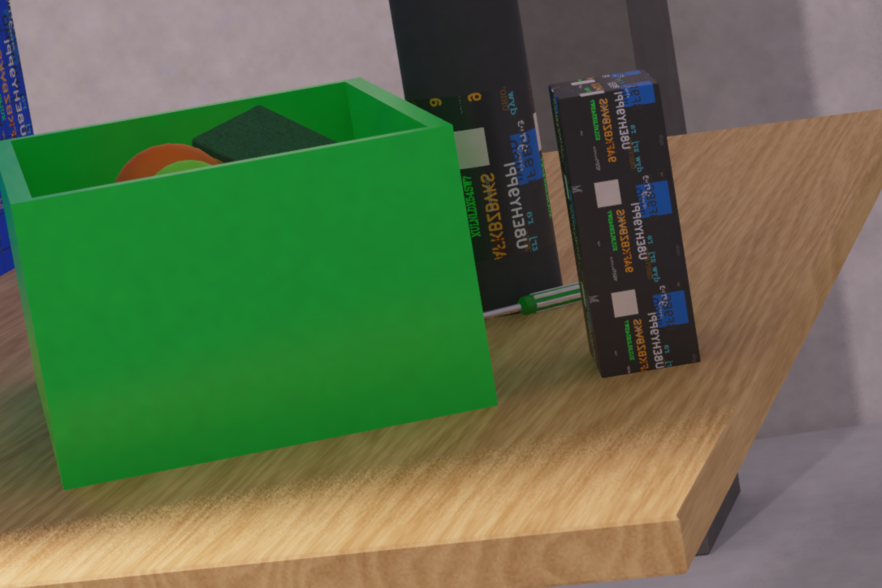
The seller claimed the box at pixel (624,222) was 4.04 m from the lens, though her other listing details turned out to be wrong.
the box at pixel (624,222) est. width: 0.07 m
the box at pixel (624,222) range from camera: 1.89 m
